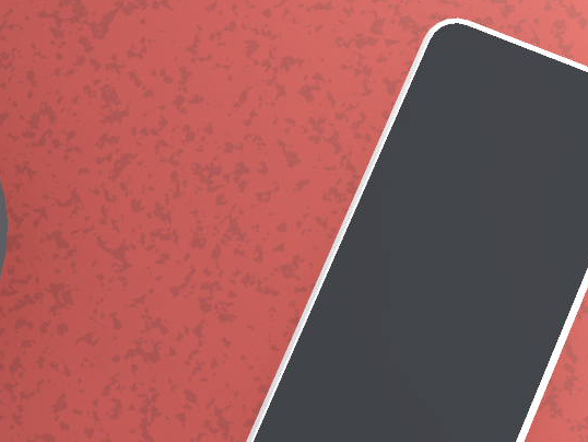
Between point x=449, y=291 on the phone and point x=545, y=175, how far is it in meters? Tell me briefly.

Somewhere around 0.042 m.

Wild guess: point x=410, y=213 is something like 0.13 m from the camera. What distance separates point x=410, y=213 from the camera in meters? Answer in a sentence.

I'd estimate 0.341 m.

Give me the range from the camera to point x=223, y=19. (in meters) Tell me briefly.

Around 0.367 m.

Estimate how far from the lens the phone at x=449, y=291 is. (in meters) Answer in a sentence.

The camera is 0.336 m from the phone at x=449, y=291.

